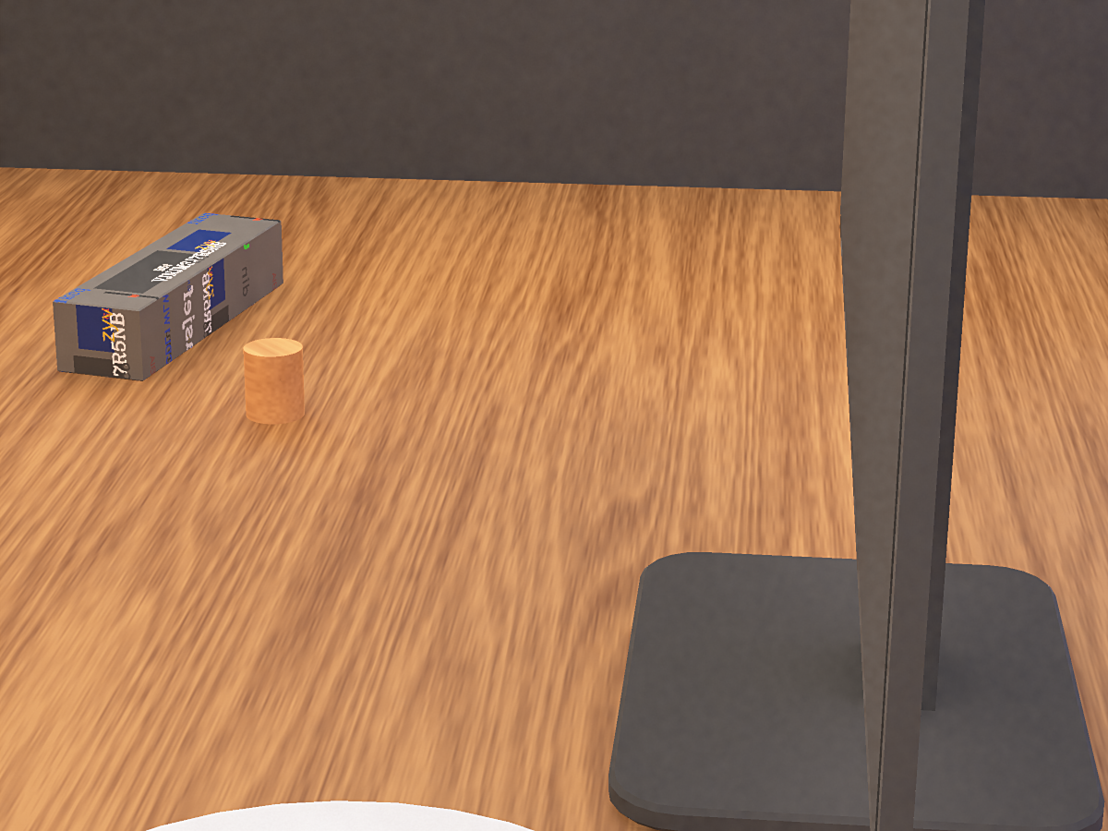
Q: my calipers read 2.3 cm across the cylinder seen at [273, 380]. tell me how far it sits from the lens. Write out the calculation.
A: True span = 2.3 cm (from the question)
Edges: (245, 381), (303, 380)
Span in pixels = sqrt((303 - 245)^2 + (381 - 380)^2) = 58 px
Focal length ≈ 2370 px
Distance = focal length * true span / span in pixels = 2370 * 2.3 / 58 = 94.0 cm
